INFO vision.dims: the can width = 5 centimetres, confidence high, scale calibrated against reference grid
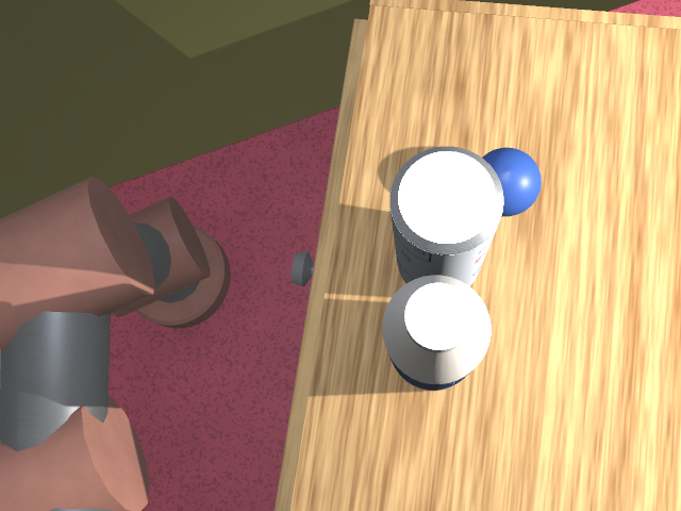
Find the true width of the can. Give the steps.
True size ≈ 5.0 cm (given)
So the width is 5.0 cm.
